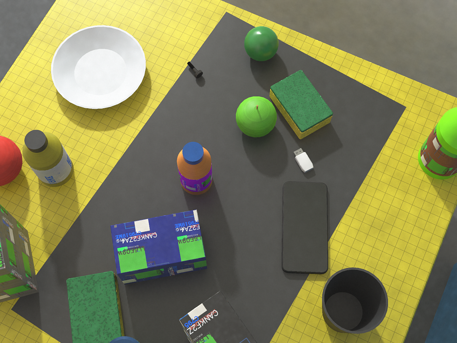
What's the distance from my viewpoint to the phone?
Around 1030 millimeters
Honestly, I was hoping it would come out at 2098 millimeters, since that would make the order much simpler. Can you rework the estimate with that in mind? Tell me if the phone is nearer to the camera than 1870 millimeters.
Yes
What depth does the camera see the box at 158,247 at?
Around 951 millimeters
